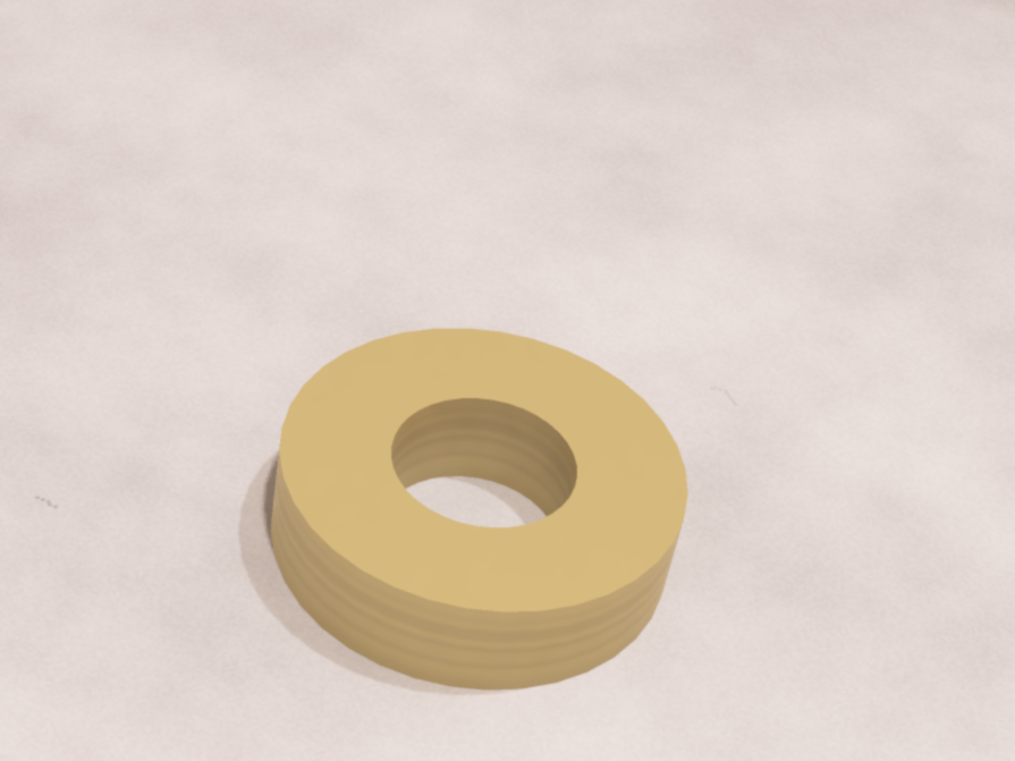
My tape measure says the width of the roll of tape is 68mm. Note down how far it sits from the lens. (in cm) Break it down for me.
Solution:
Actual span = 6.8 cm (your figure)
Opposite edges: (276, 486), (679, 531)
Span in pixels = √((679 - 276)² + (531 - 486)²) = 406 px
Focal length ≈ 2270 px
Distance from the camera = focal length × actual span / span in pixels = 2270 × 6.8 / 406 = 38.0 cm
